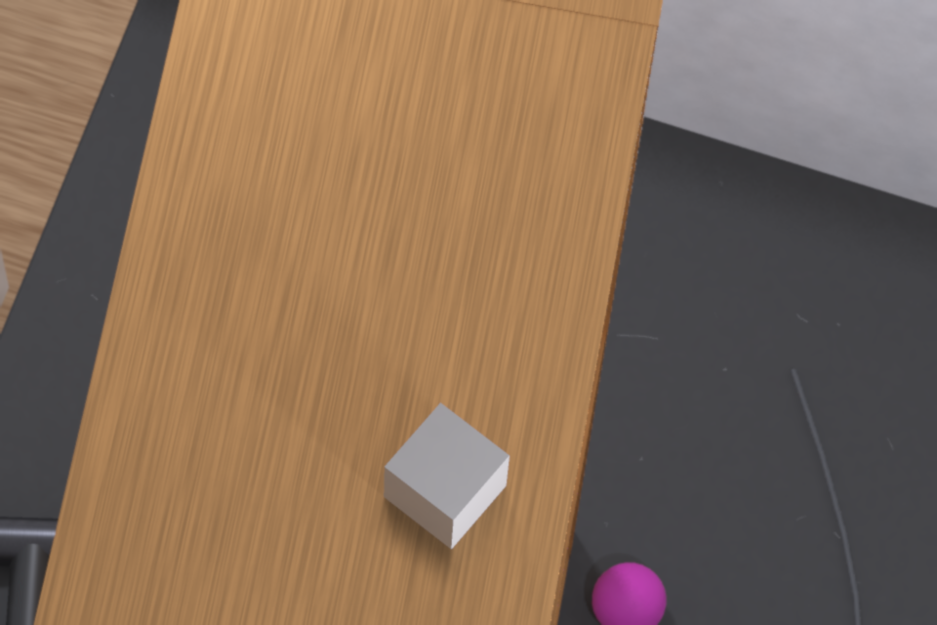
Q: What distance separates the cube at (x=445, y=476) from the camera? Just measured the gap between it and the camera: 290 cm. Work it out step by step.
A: Distance from the camera = 290.0 cm (your figure)
Answer: 290.0 cm
